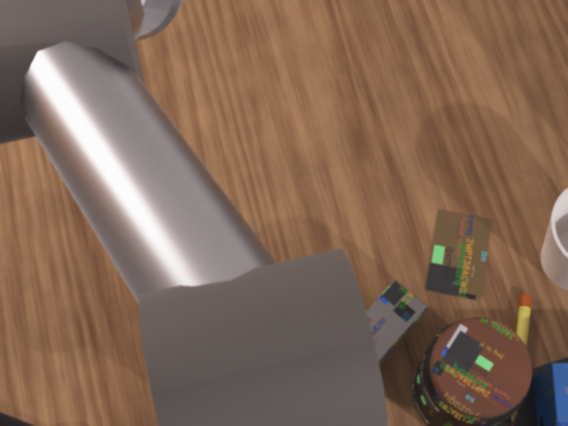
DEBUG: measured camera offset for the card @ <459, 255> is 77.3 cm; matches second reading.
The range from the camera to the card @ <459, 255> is 77.3 cm.
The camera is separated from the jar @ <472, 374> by 63.4 cm.
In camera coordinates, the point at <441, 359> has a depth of 63.8 cm.
